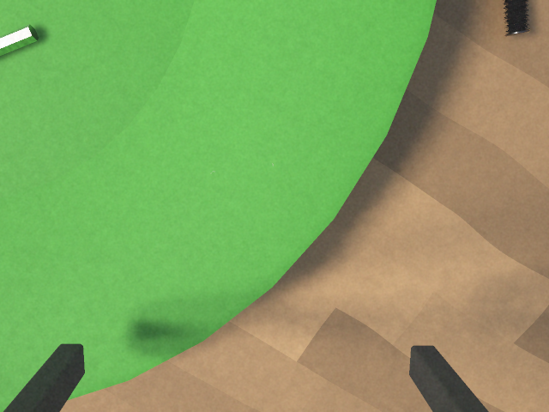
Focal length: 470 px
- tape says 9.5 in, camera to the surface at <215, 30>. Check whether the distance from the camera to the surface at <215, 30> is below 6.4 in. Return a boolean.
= false
